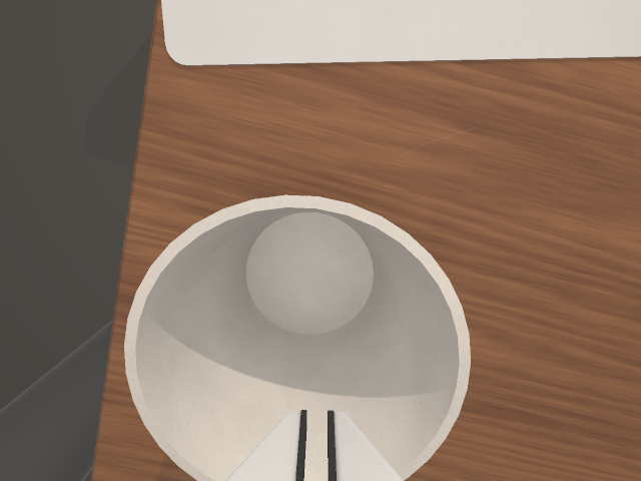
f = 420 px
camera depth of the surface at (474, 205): 186 mm
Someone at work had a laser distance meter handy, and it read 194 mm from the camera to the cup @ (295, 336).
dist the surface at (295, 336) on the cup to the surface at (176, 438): 81 mm
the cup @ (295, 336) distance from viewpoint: 194 mm
